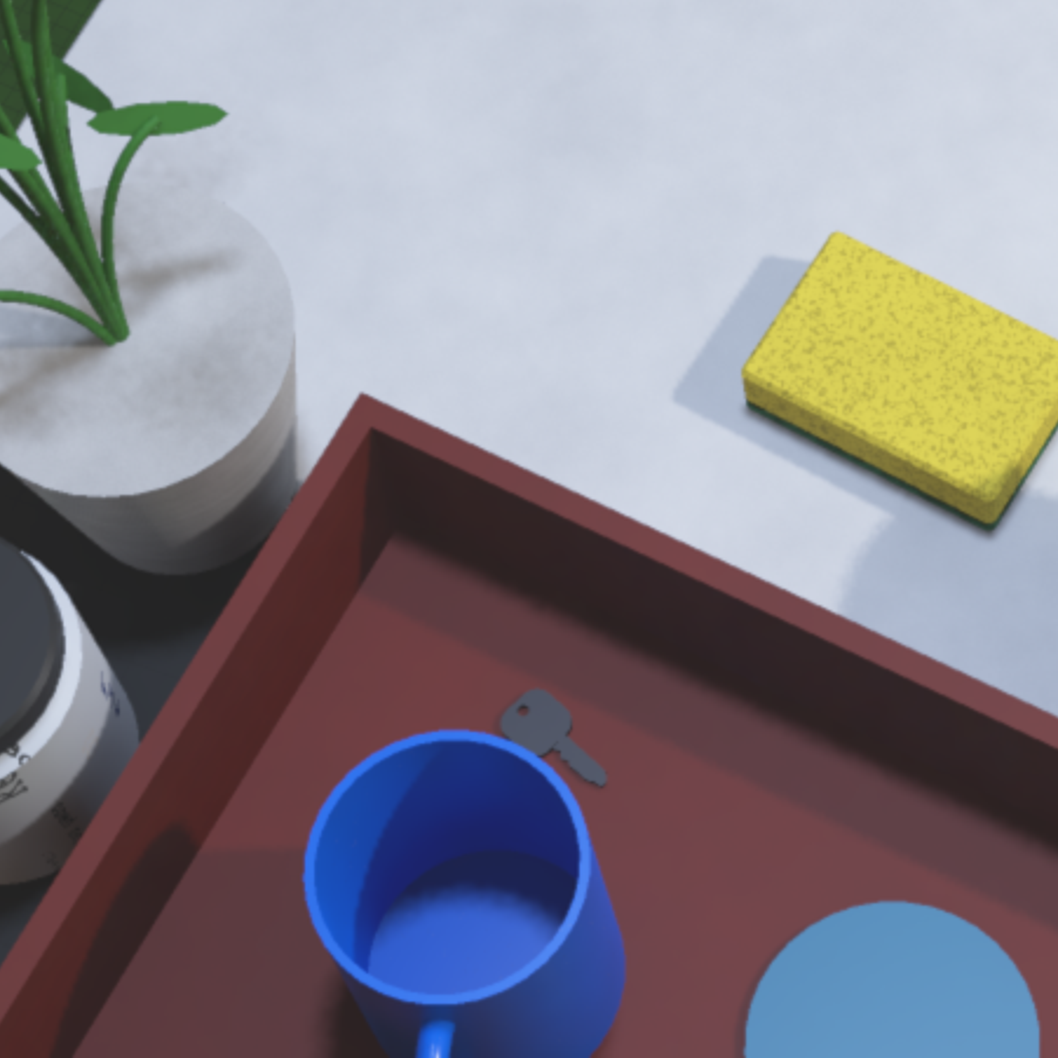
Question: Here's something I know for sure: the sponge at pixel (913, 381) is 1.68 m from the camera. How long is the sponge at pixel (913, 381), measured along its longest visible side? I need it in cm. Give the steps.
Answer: Depth ~ 168.0 cm (from the question)
Edges: (779, 310), (1044, 446)
Apparent size = sqrt((1044 - 779)**2 + (446 - 310)**2) = 298 px
Focal length ~ 3820 px
Real size = depth * apparent size / focal length = 168.0 * 298 / 3820 = 13.1 cm
